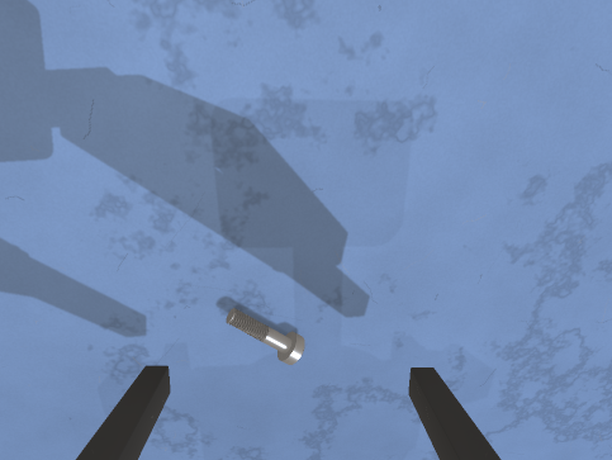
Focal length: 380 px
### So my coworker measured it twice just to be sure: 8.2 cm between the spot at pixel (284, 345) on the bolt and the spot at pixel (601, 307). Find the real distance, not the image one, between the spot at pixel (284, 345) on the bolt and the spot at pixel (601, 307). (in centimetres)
8.2 centimeters

